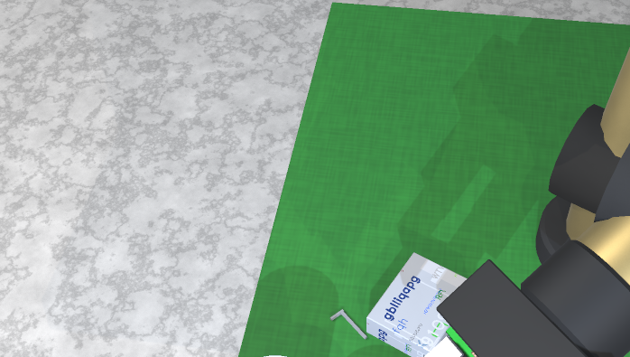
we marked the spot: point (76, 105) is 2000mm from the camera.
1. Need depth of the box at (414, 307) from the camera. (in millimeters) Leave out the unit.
733
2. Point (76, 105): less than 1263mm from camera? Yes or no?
no
